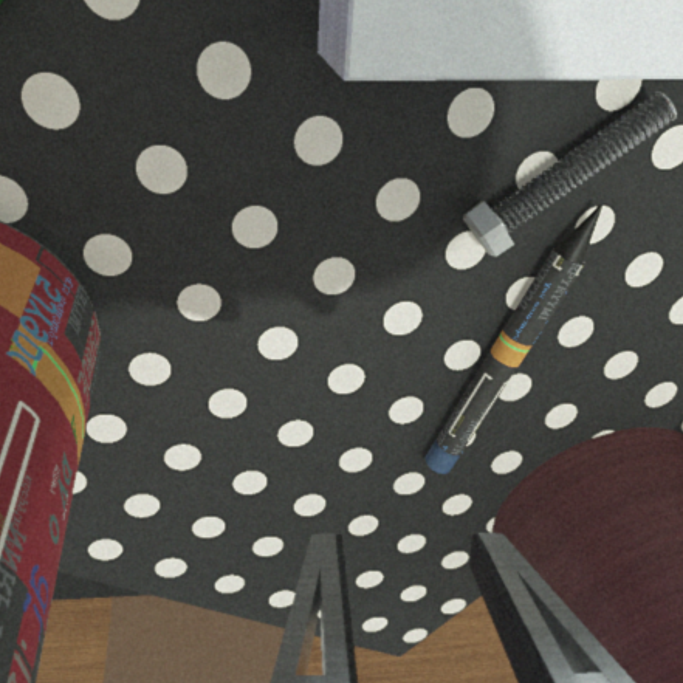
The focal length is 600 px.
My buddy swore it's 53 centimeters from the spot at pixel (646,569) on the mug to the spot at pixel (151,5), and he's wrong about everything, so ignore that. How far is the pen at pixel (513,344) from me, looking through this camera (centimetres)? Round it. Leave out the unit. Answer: 17
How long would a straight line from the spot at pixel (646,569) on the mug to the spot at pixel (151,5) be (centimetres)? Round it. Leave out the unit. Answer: 19
